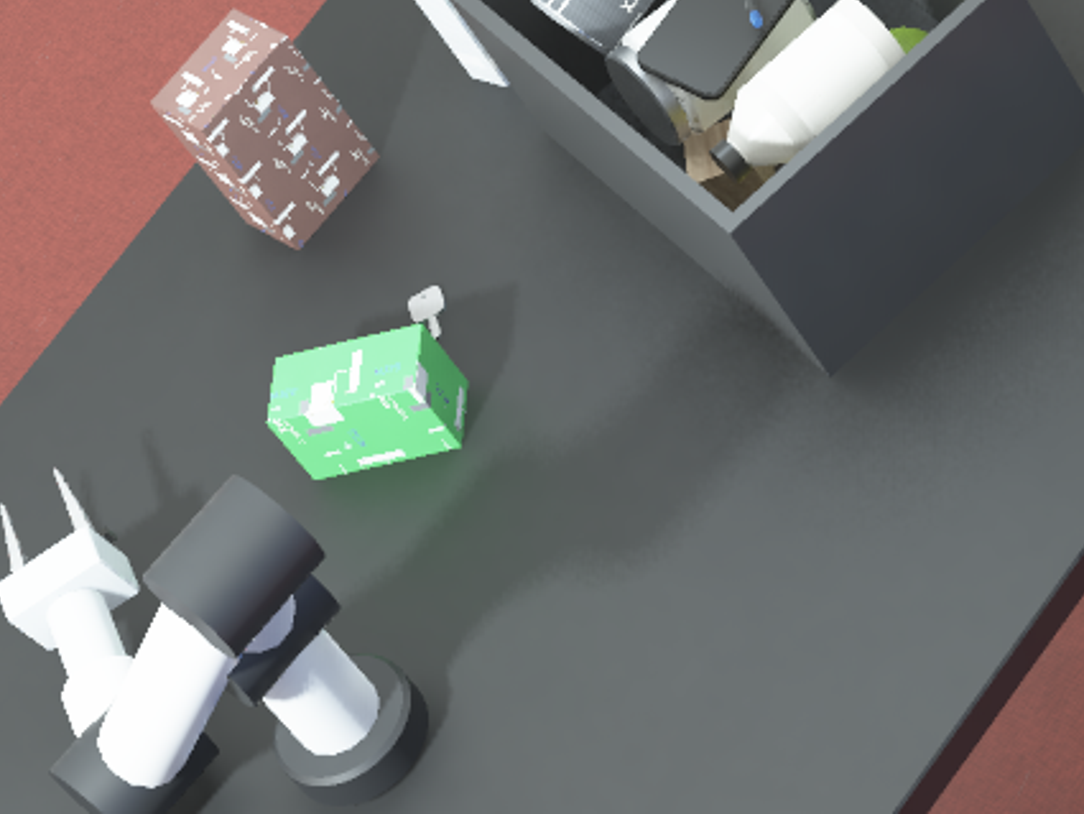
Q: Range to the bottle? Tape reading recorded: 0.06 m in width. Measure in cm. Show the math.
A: Physical span ~ 6.0 cm, as given
Edges: (770, 62), (827, 124)
Apparent span = sqrt((827 - 770)**2 + (124 - 62)**2) = 84 px
Focal length ~ 5220 px
Distance = focal length * physical span / apparent span = 5220 * 6.0 / 84 = 372.9 cm
